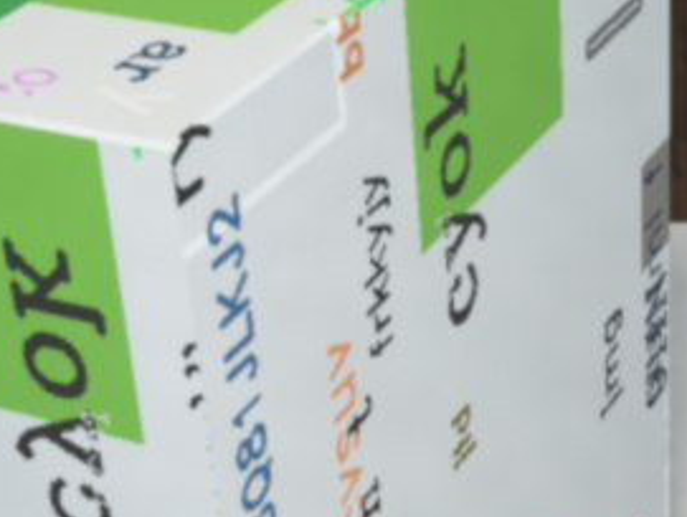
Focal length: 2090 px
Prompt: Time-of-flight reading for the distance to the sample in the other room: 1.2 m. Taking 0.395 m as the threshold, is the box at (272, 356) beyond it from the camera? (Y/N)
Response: N

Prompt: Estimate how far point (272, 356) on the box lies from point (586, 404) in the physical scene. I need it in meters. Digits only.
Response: 0.125

